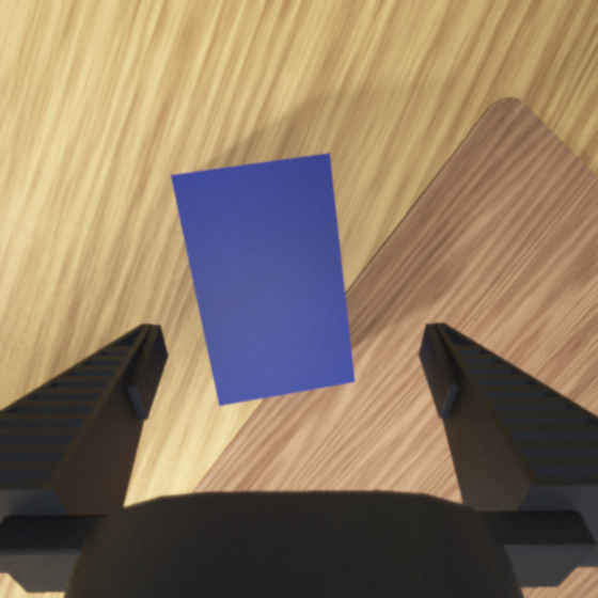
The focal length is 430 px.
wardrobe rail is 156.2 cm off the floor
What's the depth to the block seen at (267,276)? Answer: 15.4 cm.
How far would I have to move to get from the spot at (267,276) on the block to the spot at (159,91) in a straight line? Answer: 8.2 cm.
